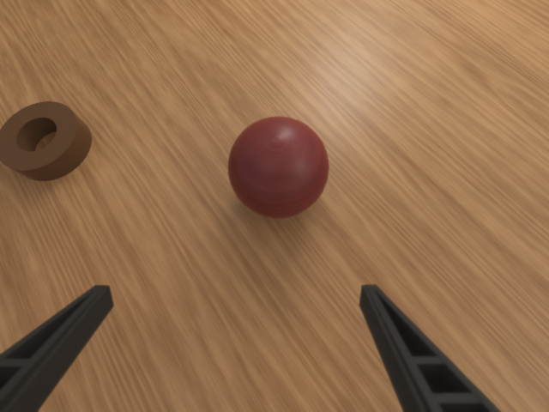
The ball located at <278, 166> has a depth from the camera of 16.6 centimetres.
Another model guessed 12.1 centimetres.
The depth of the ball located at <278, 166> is 16.6 centimetres.
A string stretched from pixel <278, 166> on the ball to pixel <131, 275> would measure 13.3 centimetres.
